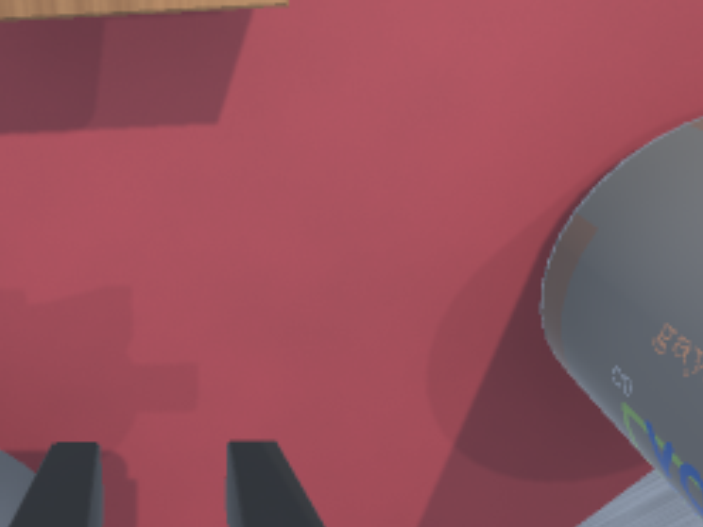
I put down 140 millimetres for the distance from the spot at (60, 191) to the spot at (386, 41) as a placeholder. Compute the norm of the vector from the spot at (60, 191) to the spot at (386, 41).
Approx. 74 millimetres
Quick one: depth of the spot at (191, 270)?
Approx. 168 millimetres
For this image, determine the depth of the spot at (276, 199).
Approx. 166 millimetres
